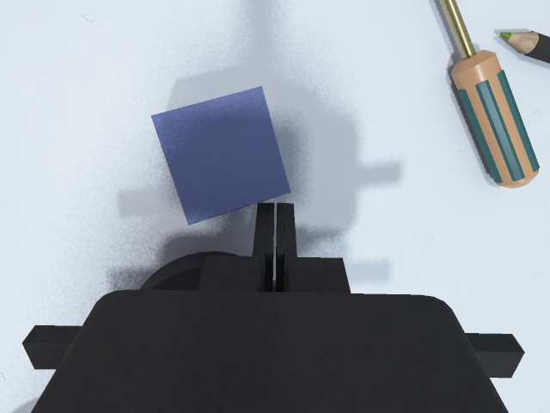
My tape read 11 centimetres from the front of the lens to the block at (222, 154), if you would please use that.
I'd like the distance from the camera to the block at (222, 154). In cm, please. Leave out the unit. 11
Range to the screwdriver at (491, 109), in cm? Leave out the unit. 14.7
